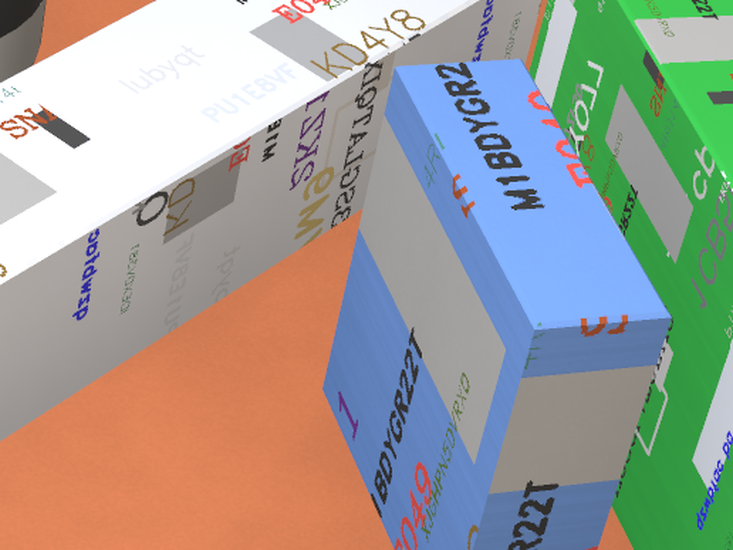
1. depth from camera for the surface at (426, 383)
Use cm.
The surface at (426, 383) sits 51.3 cm from the camera.
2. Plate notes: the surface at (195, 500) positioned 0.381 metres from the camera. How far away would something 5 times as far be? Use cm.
That would be 190.5 cm.
